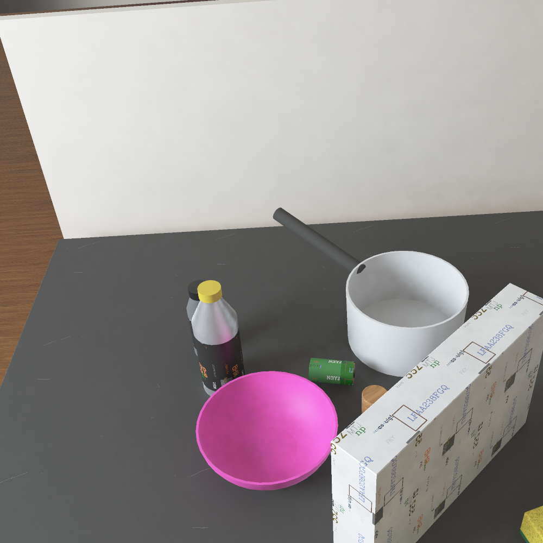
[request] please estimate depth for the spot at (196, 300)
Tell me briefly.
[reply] The depth is 0.979 m.
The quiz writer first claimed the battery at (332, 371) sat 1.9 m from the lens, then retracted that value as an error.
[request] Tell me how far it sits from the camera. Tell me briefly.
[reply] It's roughly 0.967 m from the lens.
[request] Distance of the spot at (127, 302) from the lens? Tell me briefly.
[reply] It's roughly 1.157 m from the lens.
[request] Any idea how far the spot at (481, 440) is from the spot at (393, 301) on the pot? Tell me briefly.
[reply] I'd say 0.337 m.
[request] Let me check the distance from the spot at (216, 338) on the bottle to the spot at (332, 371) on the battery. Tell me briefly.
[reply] 0.172 m
